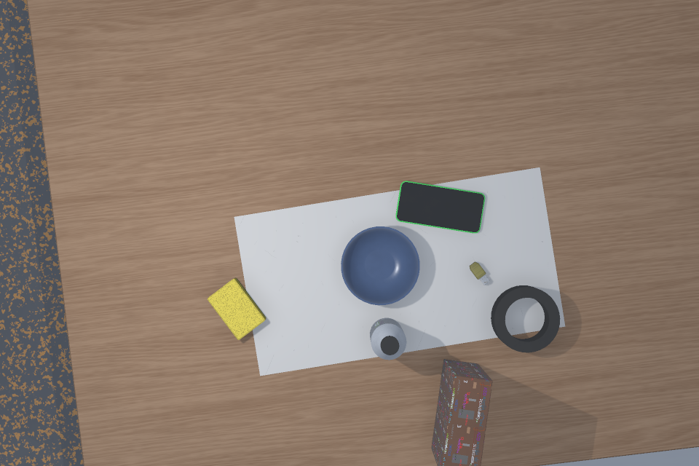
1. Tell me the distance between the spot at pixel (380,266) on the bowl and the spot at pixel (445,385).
0.24 meters
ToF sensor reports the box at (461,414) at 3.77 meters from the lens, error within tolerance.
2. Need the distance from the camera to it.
3.77 meters
